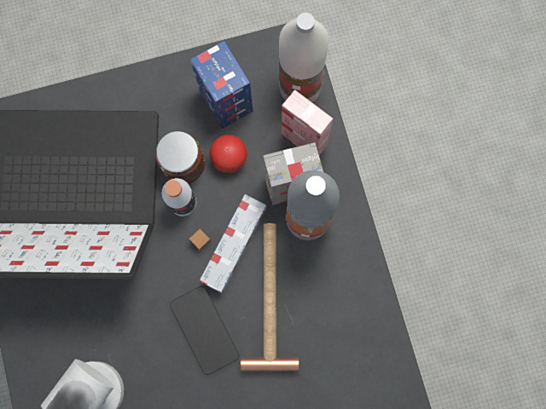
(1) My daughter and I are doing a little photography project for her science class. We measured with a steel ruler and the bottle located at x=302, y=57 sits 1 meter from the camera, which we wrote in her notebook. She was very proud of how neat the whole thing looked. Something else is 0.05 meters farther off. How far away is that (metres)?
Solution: 1.05
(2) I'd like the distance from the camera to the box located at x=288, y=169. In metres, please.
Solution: 1.03
